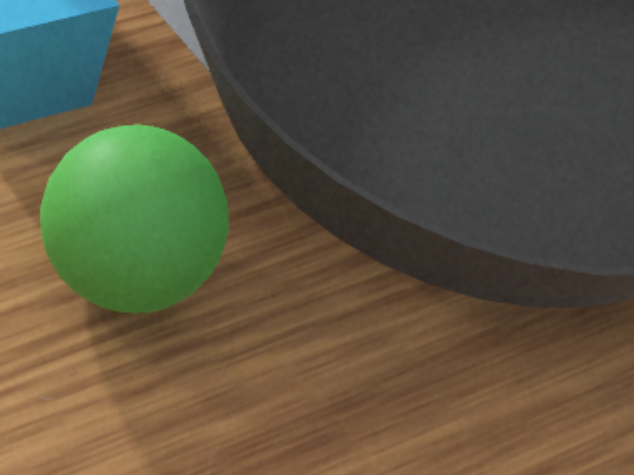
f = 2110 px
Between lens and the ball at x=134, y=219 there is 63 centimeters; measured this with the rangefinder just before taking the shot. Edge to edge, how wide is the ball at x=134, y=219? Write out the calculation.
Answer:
Distance = 63.0 cm (from the question)
Endpoints: (40, 219), (228, 219)
Size in pixels = 228 - 40 = 188 px
Real size = distance * size in pixels / focal length = 63.0 * 188 / 2110 = 5.6 cm
